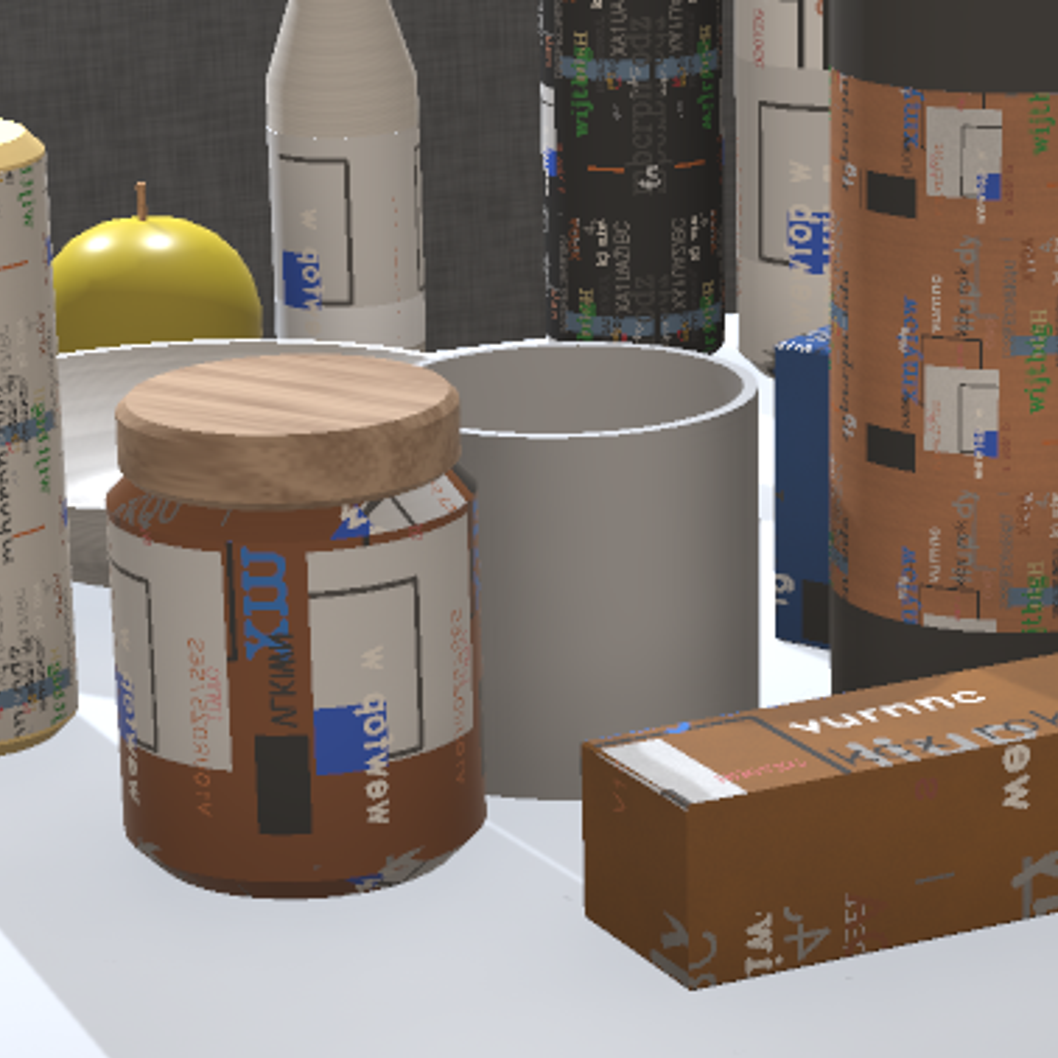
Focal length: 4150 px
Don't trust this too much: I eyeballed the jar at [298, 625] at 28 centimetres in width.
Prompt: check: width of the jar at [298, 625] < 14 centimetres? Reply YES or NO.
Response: YES

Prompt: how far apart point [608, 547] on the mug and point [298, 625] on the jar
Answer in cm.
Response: about 8.6 centimetres

